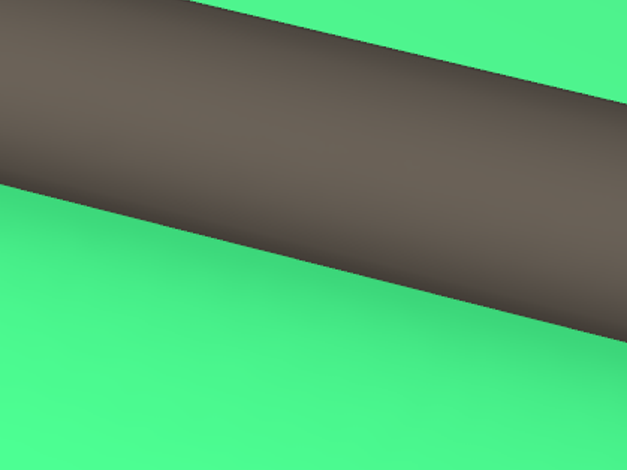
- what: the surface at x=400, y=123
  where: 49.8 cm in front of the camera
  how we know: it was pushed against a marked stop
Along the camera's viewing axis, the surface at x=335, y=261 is 50.7 cm out.
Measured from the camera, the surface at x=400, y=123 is 49.8 cm away.
